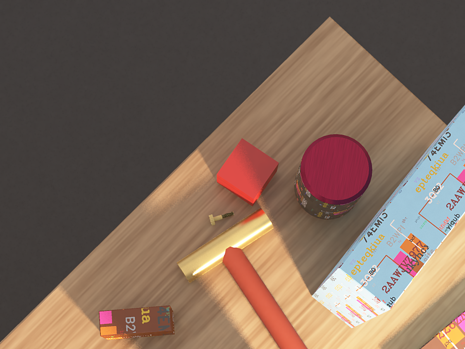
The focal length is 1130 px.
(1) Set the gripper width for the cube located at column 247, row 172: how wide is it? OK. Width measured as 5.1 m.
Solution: I think there's been a mix-up: it looks like 5.1 cm, not 5.1 m.
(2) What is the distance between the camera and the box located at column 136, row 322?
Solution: approximately 114.9 cm
